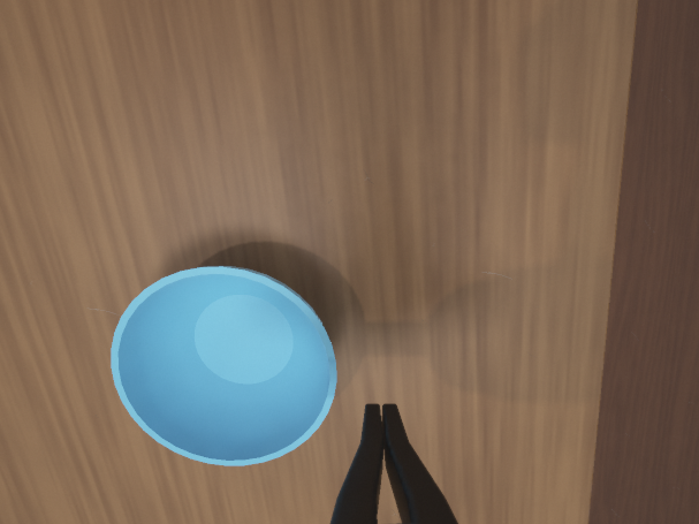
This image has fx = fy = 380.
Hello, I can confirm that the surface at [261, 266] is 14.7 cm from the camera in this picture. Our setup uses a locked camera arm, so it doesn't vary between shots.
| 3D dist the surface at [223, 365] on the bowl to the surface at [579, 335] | 14.6 cm |
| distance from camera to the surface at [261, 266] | 14.7 cm |
